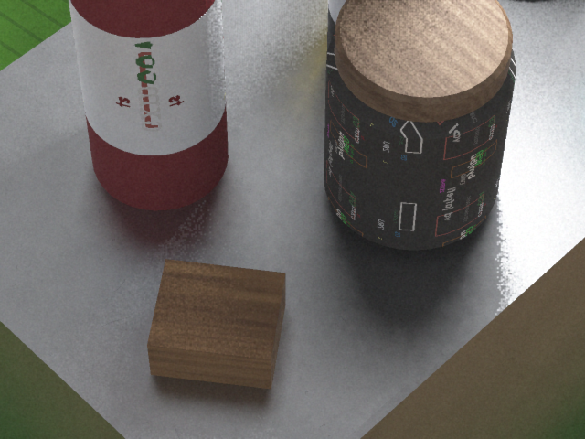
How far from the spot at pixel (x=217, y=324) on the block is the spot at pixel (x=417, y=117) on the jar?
roughly 11.7cm
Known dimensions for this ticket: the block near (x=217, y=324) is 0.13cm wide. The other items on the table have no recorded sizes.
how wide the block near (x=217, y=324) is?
It looks closer to 5.1cm, so I'd double-check that 0.13cm.
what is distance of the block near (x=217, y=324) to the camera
Approximately 75.8cm.
